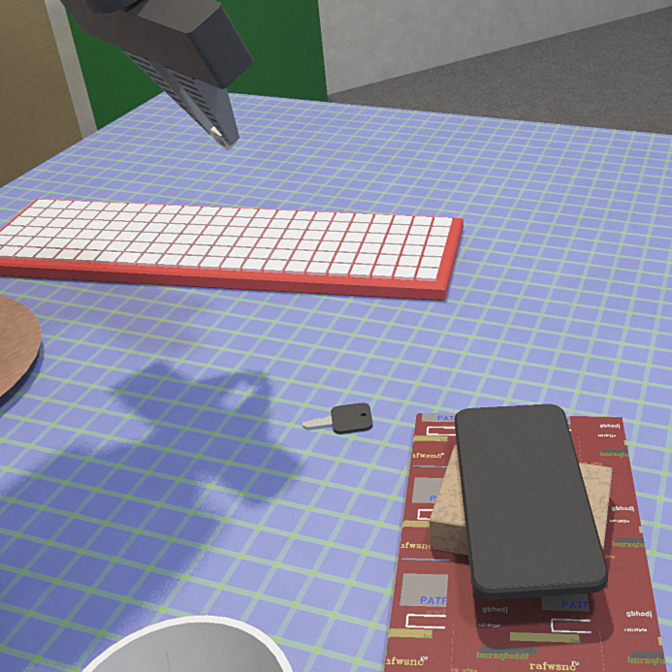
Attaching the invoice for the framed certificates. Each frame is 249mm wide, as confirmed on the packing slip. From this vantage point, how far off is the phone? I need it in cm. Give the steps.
Real span ≈ 6.7 cm
Endpoints: (464, 507), (586, 494)
Span in pixels = √((586 - 464)² + (507 - 494)²) = 123 px
Focal length ≈ 860 px
Distance = focal length · real span / span in pixels = 860 · 6.7 / 123 = 46.8 cm
